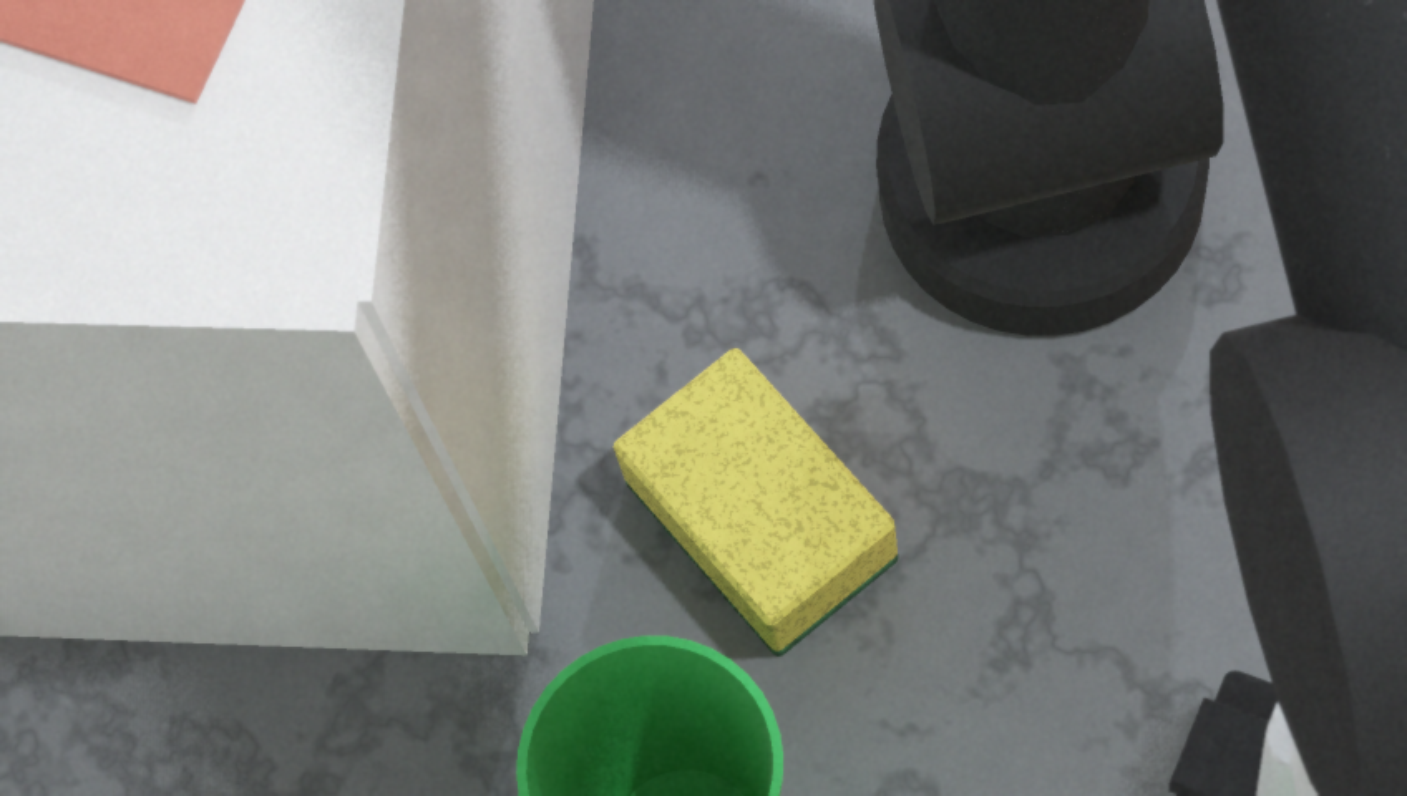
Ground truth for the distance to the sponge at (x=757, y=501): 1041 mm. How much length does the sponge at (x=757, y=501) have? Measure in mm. Roughly 92mm.
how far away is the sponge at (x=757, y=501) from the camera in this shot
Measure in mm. 1041mm.
